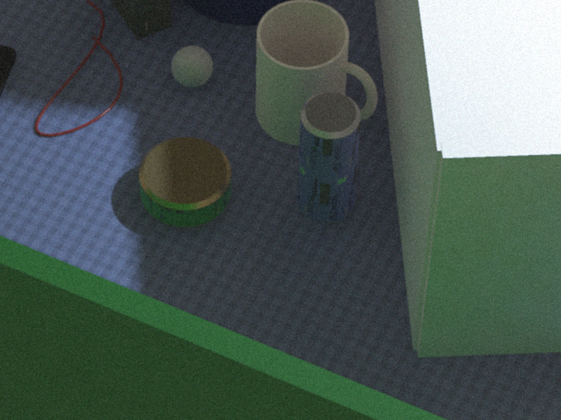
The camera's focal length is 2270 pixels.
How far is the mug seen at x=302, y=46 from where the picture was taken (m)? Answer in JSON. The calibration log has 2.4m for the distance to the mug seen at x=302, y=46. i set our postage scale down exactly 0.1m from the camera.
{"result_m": 2.4}
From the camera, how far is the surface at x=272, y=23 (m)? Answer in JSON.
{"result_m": 2.35}
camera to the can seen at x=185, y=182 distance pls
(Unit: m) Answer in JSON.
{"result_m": 2.31}
